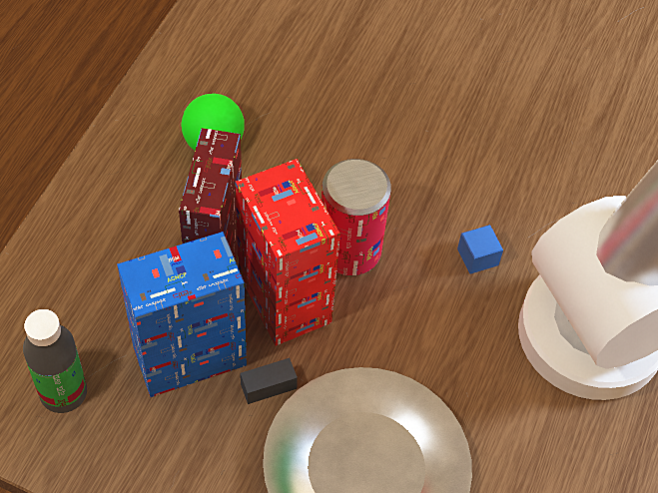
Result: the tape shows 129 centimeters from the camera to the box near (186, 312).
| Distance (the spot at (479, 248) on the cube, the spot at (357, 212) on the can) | 19 centimeters |
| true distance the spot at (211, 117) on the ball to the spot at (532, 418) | 54 centimeters |
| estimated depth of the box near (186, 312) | 129 centimeters |
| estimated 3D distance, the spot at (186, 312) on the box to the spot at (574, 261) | 43 centimeters |
